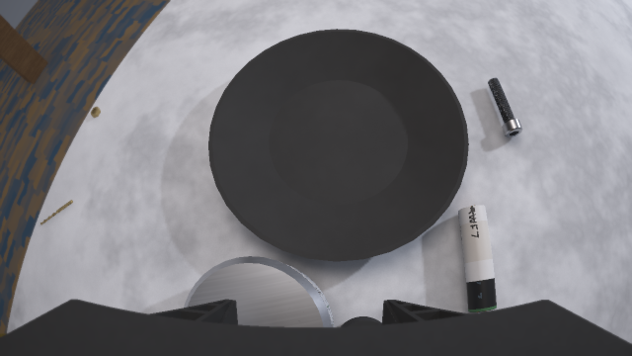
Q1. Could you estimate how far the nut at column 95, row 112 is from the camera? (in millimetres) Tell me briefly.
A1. The depth is 249 mm.

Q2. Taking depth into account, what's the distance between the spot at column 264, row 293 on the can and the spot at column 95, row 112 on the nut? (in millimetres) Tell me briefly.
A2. Roughly 251 mm in a straight line.

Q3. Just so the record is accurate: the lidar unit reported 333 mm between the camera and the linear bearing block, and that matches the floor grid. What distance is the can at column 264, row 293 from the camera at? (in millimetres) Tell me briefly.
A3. Roughly 150 mm from the viewpoint.

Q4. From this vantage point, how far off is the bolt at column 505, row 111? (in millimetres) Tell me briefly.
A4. It's roughly 200 mm from the lens.

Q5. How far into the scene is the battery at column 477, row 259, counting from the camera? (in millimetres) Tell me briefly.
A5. Roughly 162 mm.

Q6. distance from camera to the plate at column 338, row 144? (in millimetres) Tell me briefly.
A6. 209 mm from the camera.

